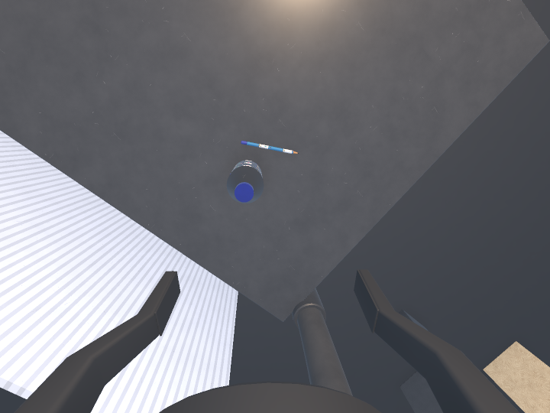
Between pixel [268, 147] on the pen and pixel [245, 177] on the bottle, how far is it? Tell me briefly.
They're about 0.178 meters apart.
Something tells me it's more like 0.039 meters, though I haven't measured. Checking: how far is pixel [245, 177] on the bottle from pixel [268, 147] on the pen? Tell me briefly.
Somewhere around 0.178 meters.
